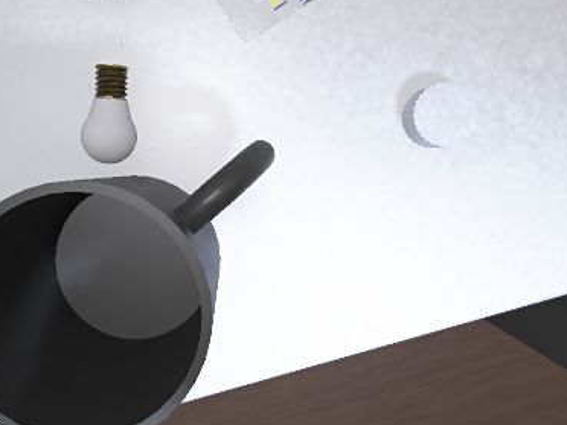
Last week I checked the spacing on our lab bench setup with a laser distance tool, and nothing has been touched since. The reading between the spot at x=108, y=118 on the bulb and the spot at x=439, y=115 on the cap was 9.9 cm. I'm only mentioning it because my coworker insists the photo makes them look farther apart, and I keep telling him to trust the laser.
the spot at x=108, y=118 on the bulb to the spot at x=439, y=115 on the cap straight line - 9.9 cm.
